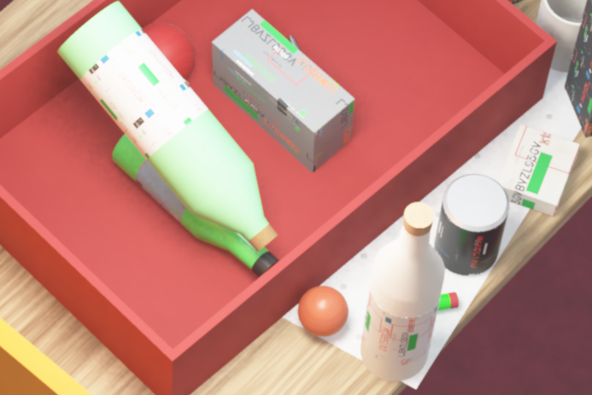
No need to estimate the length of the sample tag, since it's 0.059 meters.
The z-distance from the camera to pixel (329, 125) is 2.9 meters.
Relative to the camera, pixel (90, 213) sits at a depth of 2.9 meters.
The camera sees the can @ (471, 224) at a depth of 2.8 meters.
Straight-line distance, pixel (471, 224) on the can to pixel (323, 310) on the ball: 0.2 meters.
